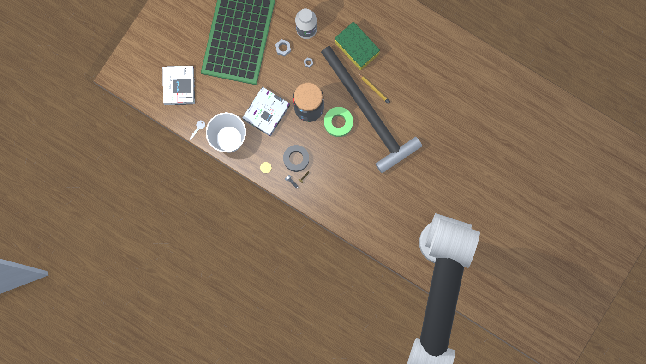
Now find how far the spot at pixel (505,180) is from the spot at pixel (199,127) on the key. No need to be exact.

0.7 meters

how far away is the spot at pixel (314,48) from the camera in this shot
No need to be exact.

2.6 meters

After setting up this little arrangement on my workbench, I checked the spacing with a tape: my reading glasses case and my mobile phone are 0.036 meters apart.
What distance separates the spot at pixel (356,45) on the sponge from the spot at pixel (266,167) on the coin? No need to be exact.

0.3 meters

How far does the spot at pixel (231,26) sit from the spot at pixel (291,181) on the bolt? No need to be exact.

0.4 meters

